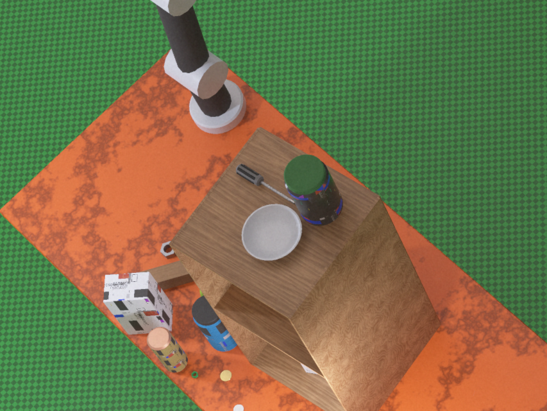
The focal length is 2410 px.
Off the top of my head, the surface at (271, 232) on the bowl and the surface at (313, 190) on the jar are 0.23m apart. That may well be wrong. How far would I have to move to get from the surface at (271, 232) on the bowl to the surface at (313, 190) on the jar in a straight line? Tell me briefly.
Around 0.18m, point to point.
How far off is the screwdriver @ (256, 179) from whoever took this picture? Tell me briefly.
The screwdriver @ (256, 179) sits about 4.56m away.
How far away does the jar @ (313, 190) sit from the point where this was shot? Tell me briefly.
About 4.38m from the camera.
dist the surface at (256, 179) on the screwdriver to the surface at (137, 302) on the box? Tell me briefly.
Looks like 0.6m.
